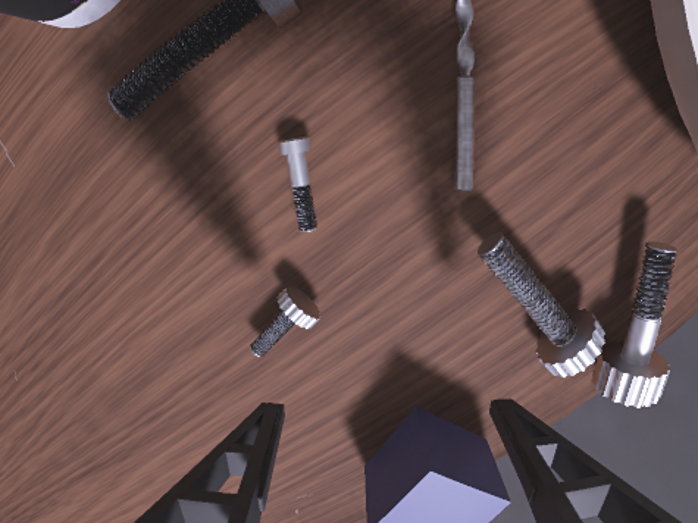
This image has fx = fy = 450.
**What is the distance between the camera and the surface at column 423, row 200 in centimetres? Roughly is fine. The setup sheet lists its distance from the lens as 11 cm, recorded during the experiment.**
11

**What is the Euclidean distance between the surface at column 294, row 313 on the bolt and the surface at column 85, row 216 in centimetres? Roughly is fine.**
7

